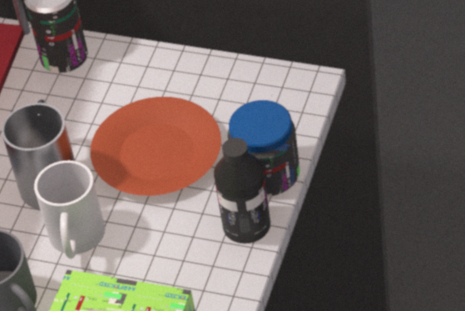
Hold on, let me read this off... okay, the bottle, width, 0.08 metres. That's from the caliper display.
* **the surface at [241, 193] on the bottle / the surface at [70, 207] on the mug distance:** 0.28 metres
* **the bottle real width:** 0.08 metres
